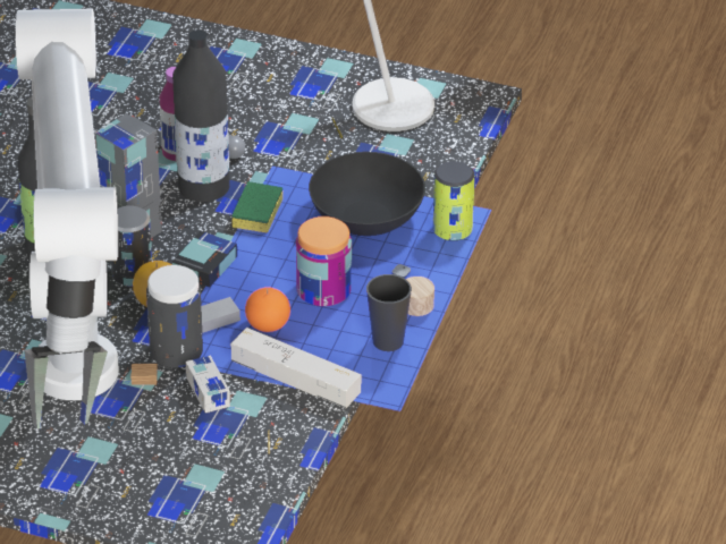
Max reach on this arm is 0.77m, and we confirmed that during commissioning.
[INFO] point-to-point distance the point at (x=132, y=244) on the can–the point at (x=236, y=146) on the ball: 0.37m
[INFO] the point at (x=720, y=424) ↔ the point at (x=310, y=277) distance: 1.2m
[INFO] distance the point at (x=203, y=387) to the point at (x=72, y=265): 0.49m
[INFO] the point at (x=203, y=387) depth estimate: 4.4m
